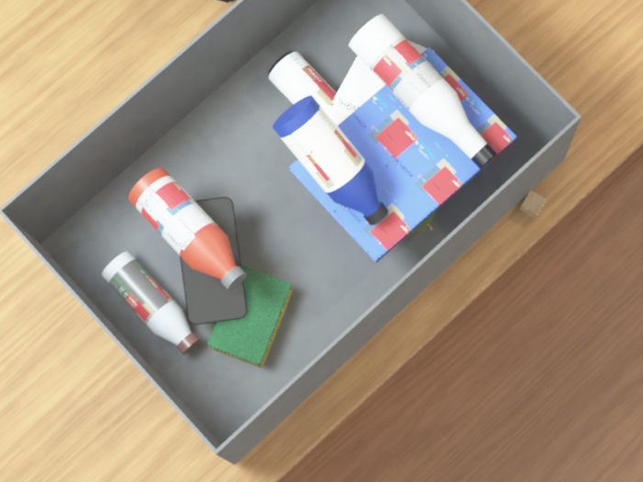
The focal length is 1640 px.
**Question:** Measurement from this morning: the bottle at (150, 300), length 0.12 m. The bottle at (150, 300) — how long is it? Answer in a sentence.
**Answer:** It's 0.12 m long.

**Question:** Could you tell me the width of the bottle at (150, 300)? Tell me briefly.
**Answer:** 0.04 m wide.

